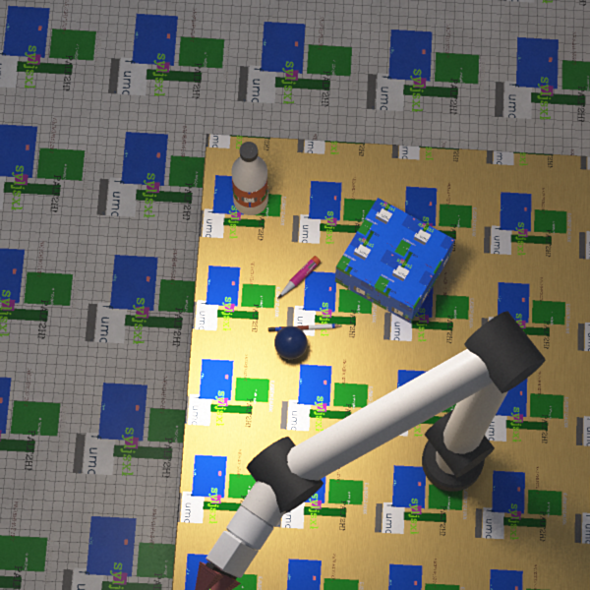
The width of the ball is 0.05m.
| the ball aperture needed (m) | 0.05 |
